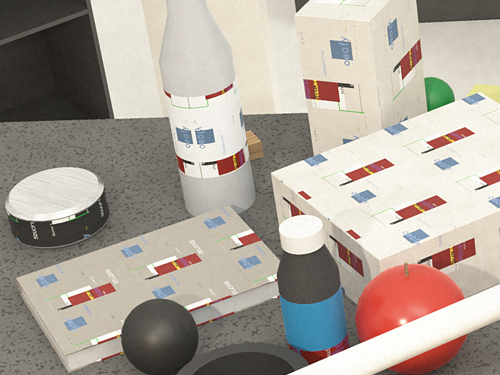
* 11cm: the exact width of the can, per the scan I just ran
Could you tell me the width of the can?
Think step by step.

True size ≈ 11.0 cm, as given
Answer: 11.0 cm
